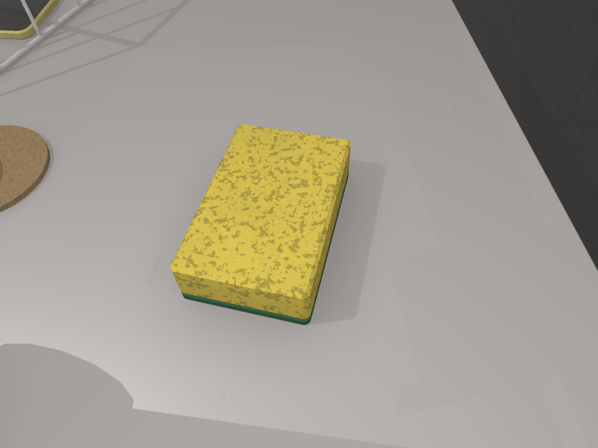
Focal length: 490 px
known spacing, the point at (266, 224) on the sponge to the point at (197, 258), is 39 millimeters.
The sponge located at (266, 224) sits 252 millimeters from the camera.
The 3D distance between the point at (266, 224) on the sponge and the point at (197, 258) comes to 39 millimeters.
